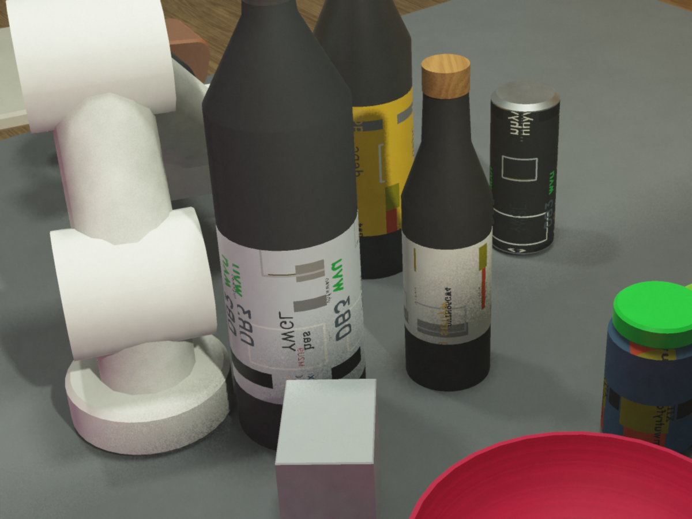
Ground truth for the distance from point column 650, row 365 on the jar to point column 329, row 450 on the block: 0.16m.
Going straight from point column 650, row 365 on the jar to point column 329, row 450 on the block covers 0.16m.
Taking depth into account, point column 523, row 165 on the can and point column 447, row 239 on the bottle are 0.15m apart.
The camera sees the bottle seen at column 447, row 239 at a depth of 0.62m.
